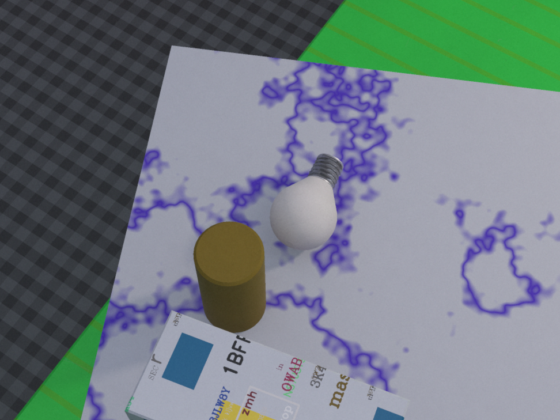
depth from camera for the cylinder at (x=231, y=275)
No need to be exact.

46 centimetres

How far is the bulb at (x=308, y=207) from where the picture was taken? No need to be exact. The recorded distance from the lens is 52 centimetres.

52 centimetres

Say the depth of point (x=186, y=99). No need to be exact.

60 centimetres

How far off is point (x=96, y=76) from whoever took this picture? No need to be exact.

164 centimetres

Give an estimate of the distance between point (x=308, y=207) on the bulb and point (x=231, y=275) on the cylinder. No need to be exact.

8 centimetres

